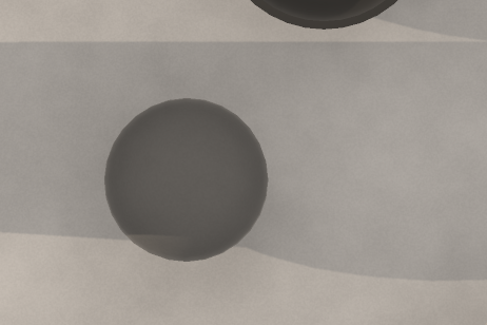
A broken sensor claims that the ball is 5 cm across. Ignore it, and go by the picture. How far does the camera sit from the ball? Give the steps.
Physical size ~ 5.5 cm
Edge pixels: (128, 237), (243, 122)
Apparent size = sqrt((243 - 128)**2 + (237 - 122)**2) = 163 px
Focal length ~ 1440 px
Distance from the camera = focal length * physical size / apparent size = 1440 * 5.5 / 163 = 48.6 cm
